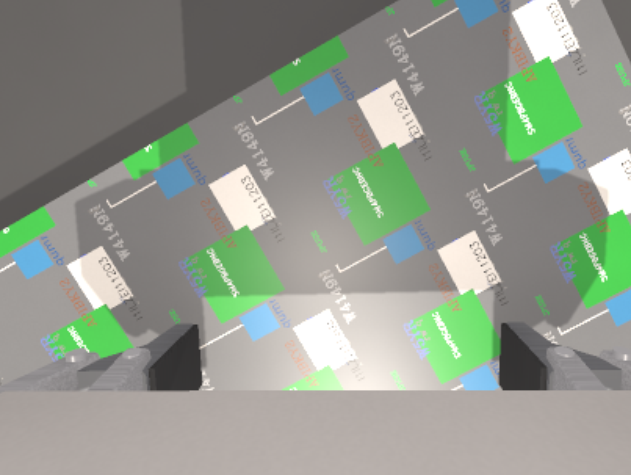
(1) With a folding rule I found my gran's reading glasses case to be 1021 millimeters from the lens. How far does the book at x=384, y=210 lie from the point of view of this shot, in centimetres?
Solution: 12 centimetres
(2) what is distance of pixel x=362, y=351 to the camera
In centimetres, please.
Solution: 12.9 centimetres
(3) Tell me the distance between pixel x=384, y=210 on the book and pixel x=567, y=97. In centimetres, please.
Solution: 7 centimetres
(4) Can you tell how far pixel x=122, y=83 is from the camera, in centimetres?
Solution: 15.1 centimetres
